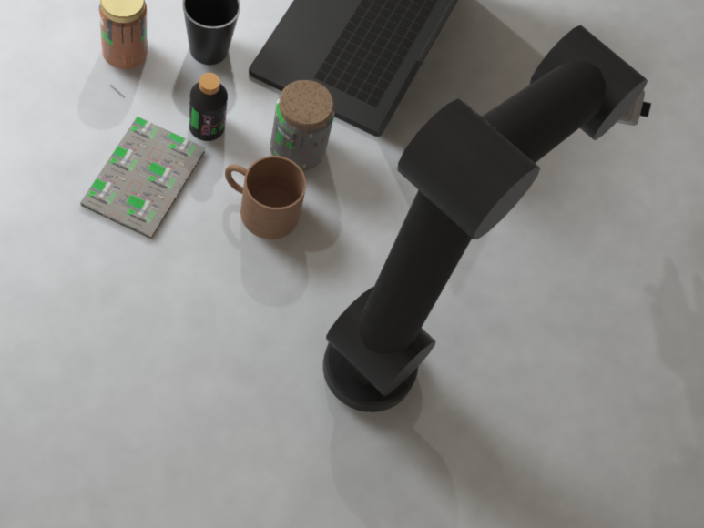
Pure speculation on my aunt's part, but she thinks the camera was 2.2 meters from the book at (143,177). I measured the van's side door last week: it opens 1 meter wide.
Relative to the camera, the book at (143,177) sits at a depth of 1.77 meters.
